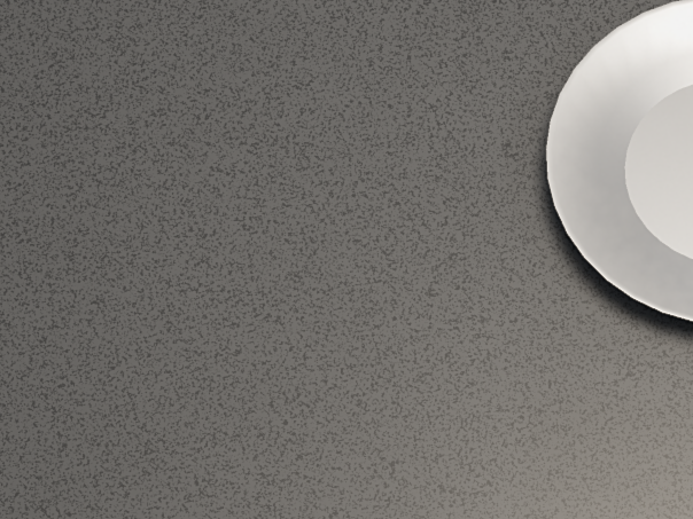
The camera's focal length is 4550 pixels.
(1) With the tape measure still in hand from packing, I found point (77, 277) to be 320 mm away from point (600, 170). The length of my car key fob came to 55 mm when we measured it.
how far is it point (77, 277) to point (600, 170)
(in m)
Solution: From point (77, 277) to point (600, 170) it is 0.32 metres.
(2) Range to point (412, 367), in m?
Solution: Along the camera's viewing axis, point (412, 367) is 2.69 metres out.
